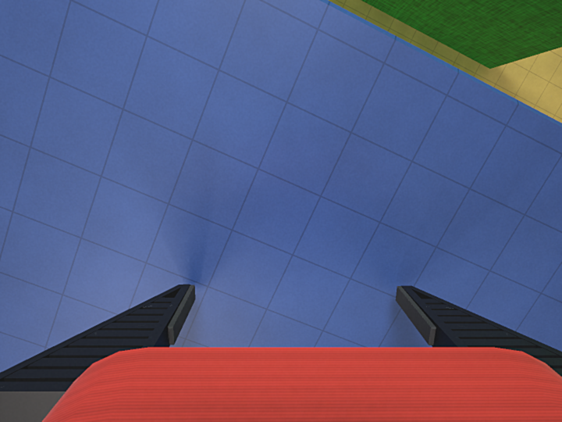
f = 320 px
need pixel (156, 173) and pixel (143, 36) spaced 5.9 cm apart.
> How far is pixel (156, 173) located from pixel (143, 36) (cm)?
Around 4.5 cm.
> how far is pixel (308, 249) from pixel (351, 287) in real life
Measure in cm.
Approximately 2.4 cm.
